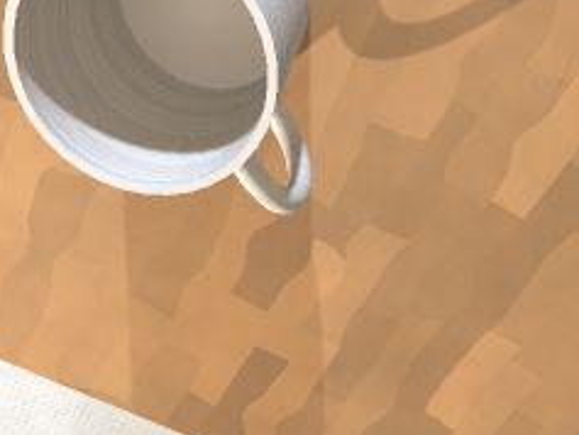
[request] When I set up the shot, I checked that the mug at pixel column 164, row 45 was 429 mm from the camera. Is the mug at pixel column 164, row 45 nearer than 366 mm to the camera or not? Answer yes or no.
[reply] no
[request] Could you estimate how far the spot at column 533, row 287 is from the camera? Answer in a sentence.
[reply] Relative to the camera, the spot at column 533, row 287 sits at a depth of 475 mm.
